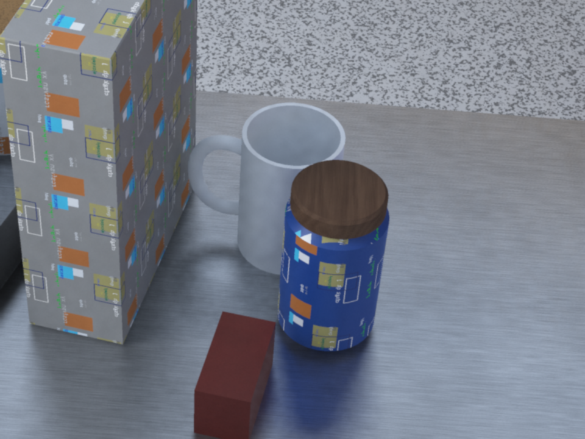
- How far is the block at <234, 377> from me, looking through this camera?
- Approximately 782 mm.
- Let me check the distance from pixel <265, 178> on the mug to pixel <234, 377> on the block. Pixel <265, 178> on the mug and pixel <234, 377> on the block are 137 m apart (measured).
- About 137 mm, going by the photo. Is 137 m a typo?
